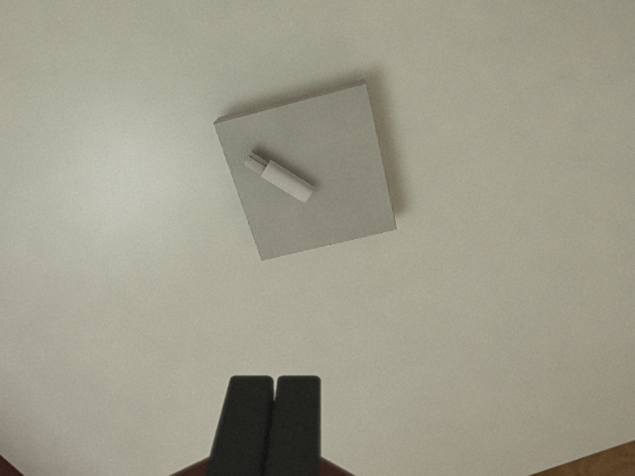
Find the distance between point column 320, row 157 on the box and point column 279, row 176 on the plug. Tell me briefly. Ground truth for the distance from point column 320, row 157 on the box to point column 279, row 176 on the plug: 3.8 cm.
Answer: Straight line: 3.8 cm.
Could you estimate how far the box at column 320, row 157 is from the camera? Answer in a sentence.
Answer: The depth is 38.9 cm.
